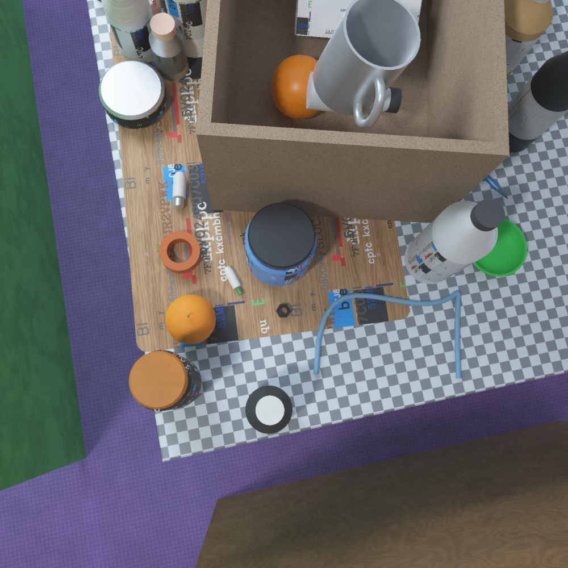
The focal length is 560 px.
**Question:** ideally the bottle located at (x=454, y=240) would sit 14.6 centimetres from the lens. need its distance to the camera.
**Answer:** The bottle located at (x=454, y=240) has a depth from the camera of 59.6 centimetres.

